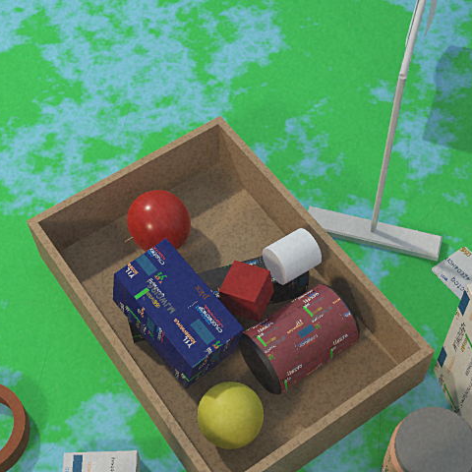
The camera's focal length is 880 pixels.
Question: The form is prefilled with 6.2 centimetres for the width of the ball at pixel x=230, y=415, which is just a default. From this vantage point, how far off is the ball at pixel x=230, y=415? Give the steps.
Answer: Real span ≈ 6.4 cm
Edges: (198, 415), (263, 415)
Span in pixels = 263 - 198 = 65 px
Depth = focal length × real span / span in pixels = 880 × 6.4 / 65 = 86.6 cm
